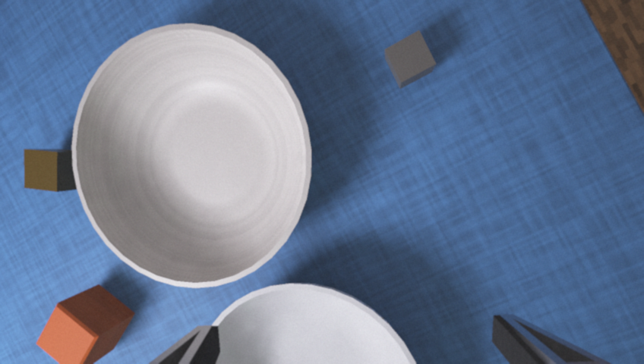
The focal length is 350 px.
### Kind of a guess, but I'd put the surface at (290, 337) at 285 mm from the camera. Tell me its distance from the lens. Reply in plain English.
The distance between the lens and the surface at (290, 337) is 234 mm.

